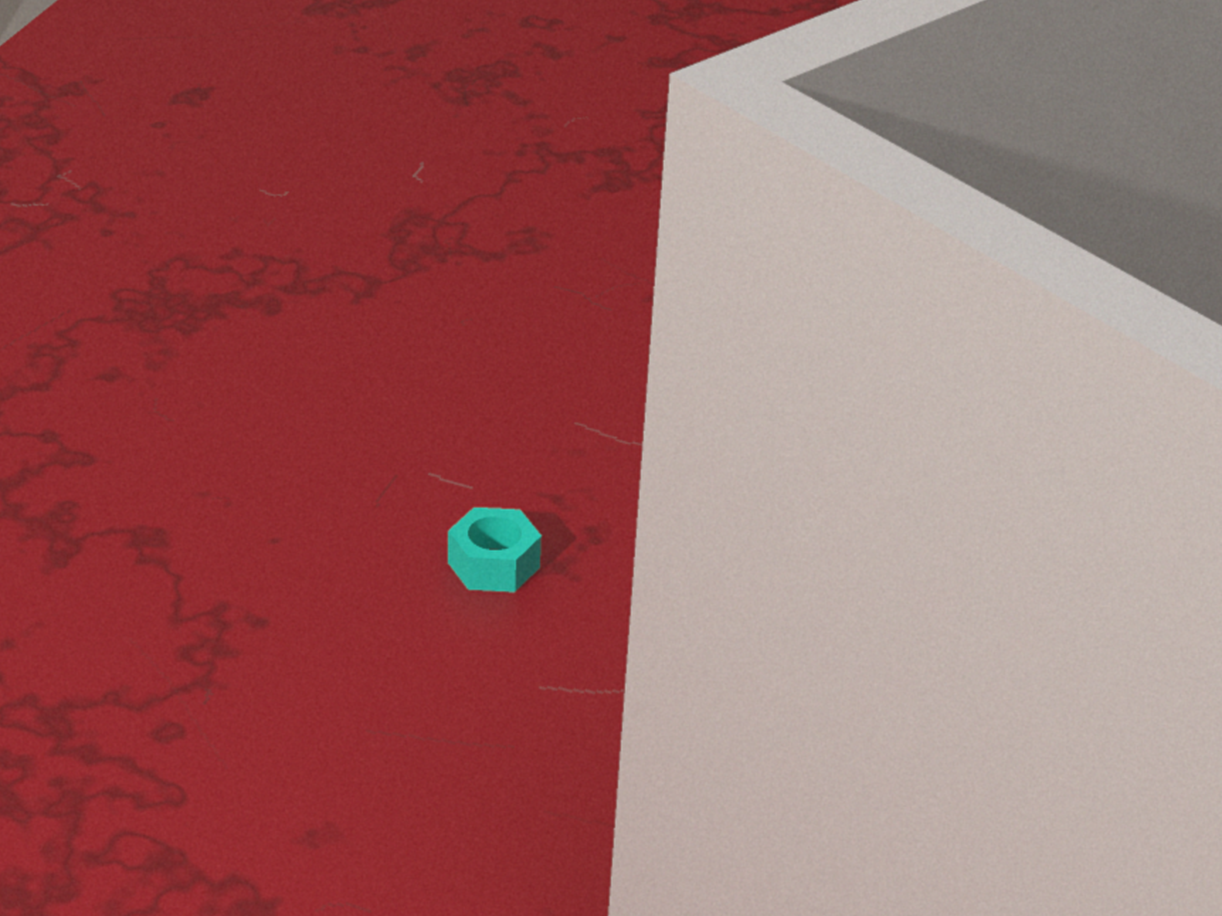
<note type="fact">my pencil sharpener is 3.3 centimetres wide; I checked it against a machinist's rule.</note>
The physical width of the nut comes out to 1.8 centimetres.
